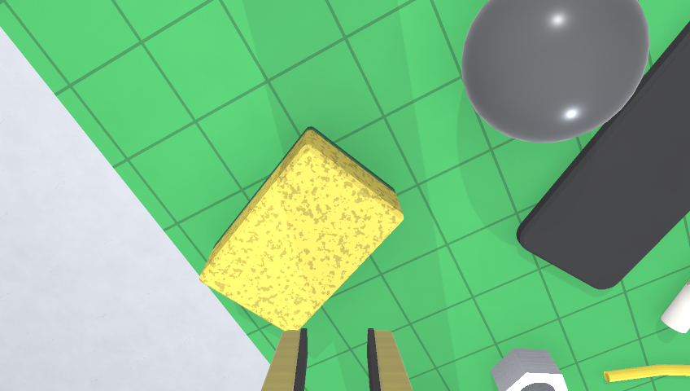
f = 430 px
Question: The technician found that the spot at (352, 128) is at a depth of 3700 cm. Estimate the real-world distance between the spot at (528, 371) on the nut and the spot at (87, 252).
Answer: 101.4 cm.

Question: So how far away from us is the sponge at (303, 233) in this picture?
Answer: 20.2 cm.

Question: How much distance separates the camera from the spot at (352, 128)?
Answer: It looks closer to 21.6 cm, so I'd double-check that 3700 cm.

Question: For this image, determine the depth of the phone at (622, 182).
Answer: 22.4 cm.

